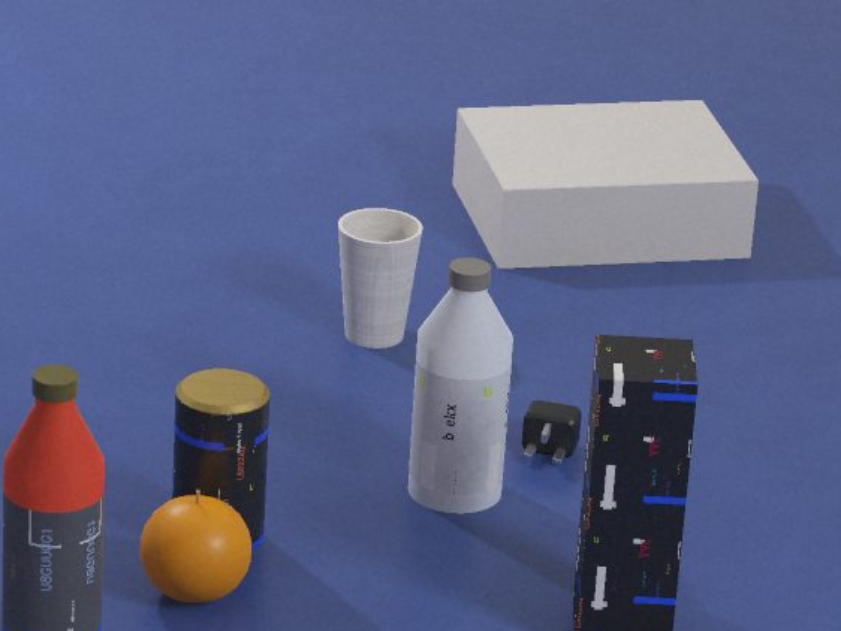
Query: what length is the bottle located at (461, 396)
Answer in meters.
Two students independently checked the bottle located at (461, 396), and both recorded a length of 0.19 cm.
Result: About 0.19m, going by the photo. Is 0.19 cm a typo?
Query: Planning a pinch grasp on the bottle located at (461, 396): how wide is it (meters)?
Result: Looks like 0.07m.
